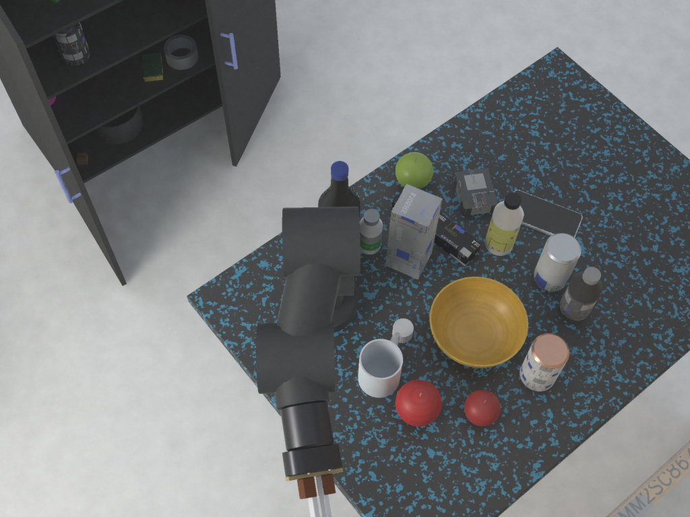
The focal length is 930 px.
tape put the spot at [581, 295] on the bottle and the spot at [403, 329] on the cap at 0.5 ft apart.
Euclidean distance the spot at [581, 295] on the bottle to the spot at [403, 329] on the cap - 0.5 ft.
